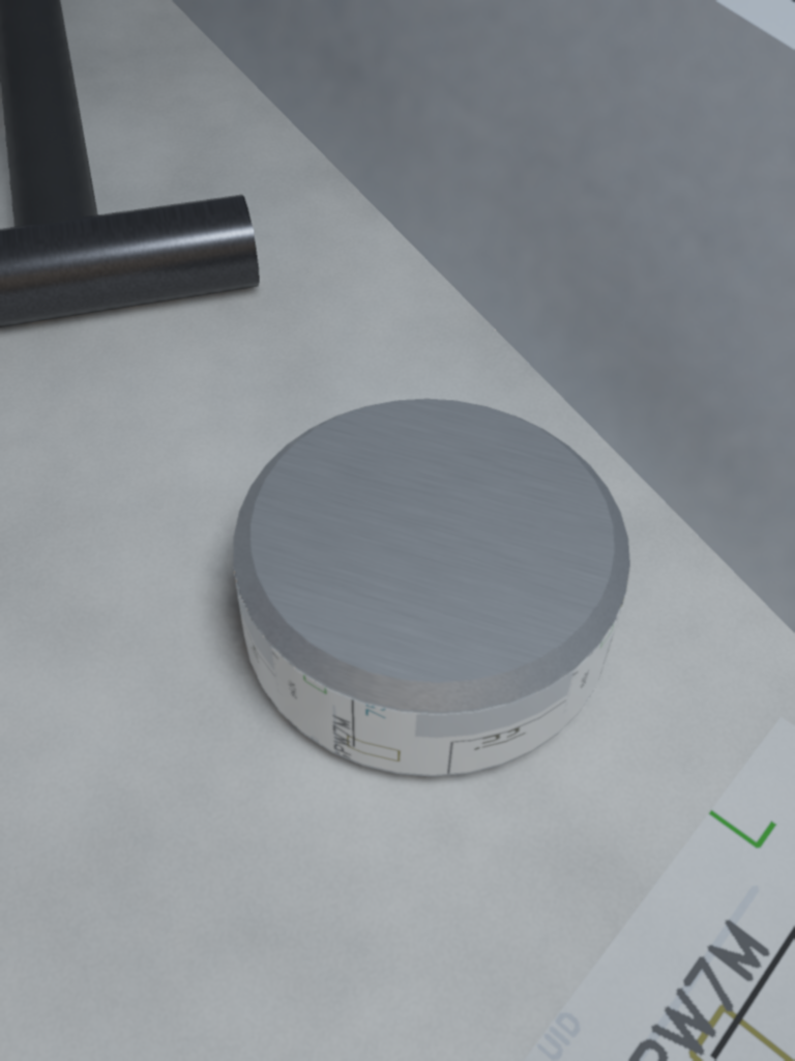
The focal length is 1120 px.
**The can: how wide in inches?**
3.2 inches

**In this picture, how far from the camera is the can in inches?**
8.9 inches

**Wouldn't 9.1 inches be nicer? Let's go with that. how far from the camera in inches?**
8.9 inches

